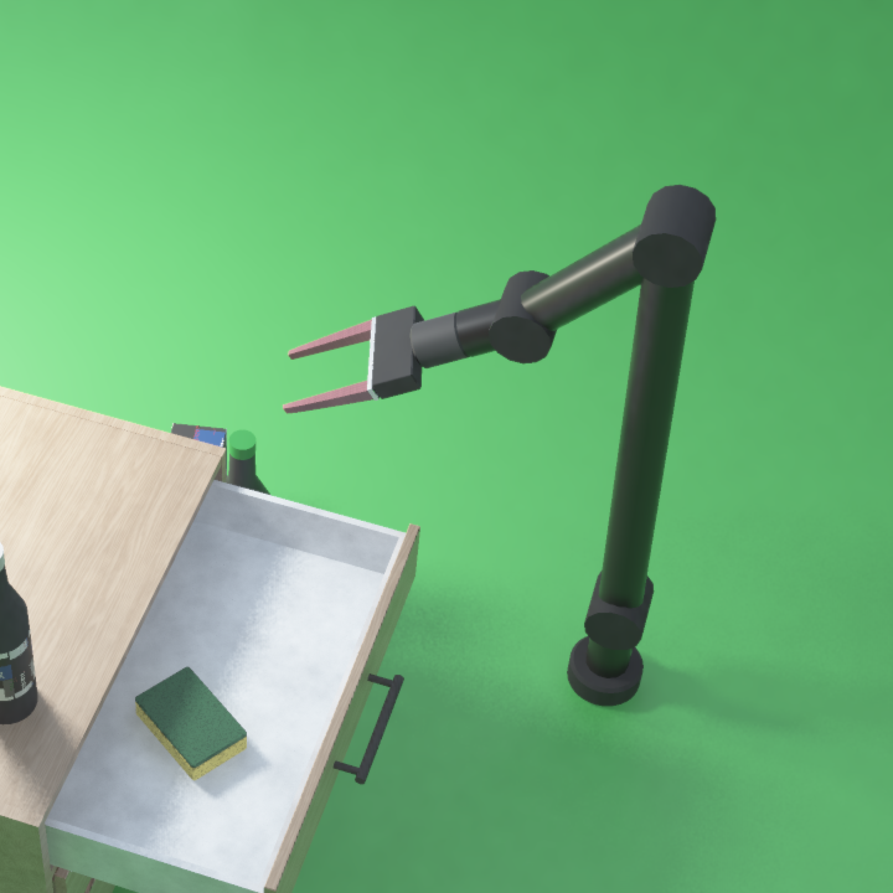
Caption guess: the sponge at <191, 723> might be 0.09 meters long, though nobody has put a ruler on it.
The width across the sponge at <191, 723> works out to 0.07 meters.
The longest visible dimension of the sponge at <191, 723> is 0.11 meters.
